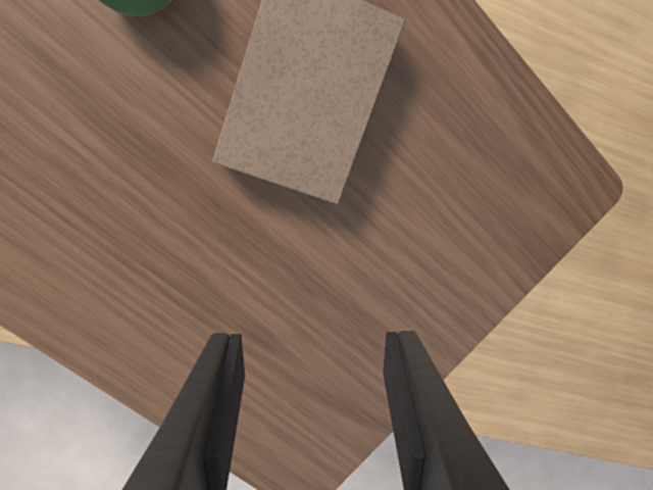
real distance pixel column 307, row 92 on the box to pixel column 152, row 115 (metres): 0.123
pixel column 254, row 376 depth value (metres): 0.451
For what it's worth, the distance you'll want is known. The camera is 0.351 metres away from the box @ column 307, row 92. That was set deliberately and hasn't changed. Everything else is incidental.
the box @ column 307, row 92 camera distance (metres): 0.351
